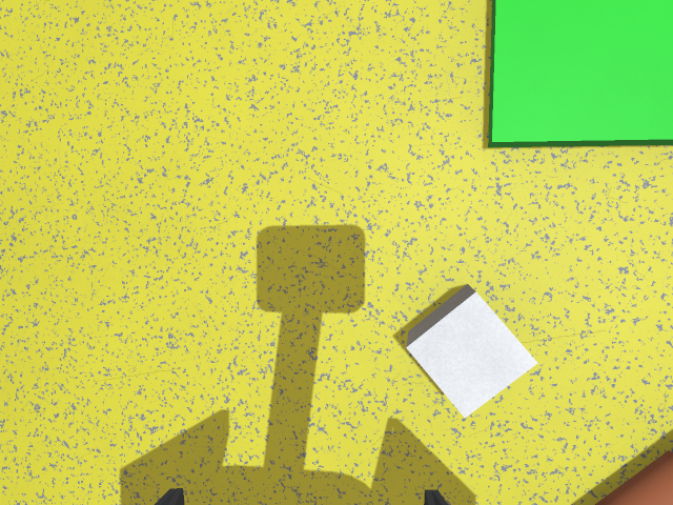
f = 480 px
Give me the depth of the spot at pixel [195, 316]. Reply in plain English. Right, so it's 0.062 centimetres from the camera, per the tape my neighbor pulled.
That 0.062 centimetres doesn't fit this picture. I'd estimate 18.8 centimetres.
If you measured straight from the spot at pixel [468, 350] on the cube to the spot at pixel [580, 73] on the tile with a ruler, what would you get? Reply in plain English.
About 9.5 centimetres.
